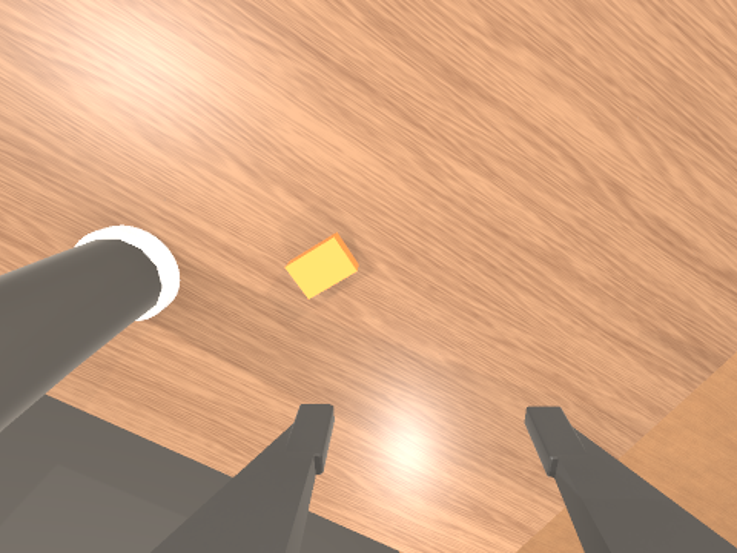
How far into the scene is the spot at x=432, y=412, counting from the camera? Roughly 424 millimetres
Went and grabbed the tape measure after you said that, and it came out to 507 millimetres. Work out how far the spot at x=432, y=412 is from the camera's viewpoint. 507 millimetres
